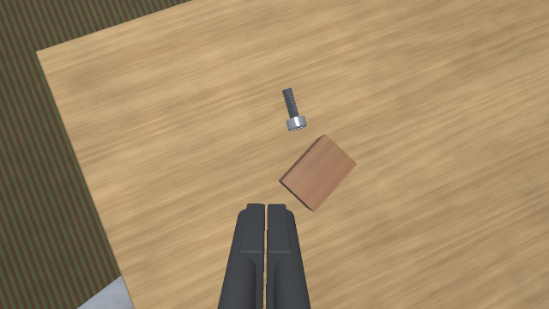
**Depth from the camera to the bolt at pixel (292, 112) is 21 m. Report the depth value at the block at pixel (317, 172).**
Around 19.2cm

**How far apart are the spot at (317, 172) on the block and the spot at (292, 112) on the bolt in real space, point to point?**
Around 5.1cm

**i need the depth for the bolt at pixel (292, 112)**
It looks closer to 20.7cm, so I'd double-check that 21 m.

